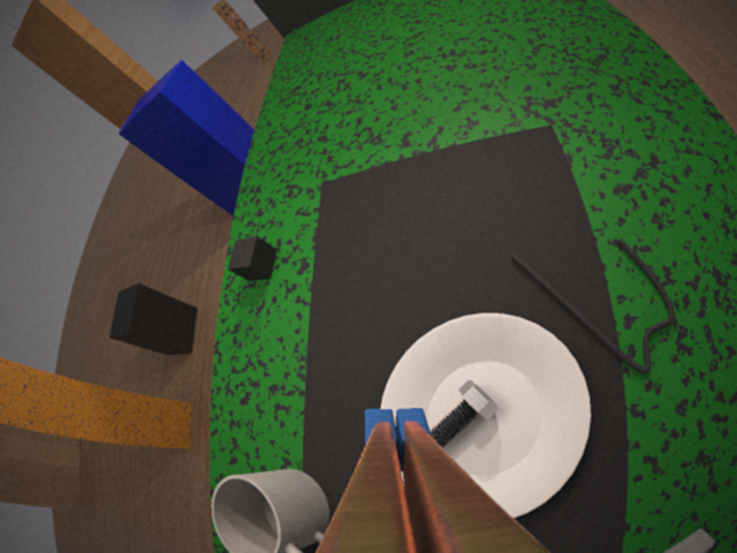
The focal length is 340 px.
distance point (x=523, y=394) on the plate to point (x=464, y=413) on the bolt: 5 centimetres
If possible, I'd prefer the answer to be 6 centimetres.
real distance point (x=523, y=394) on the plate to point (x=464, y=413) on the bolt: 5 centimetres
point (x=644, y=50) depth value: 30 centimetres
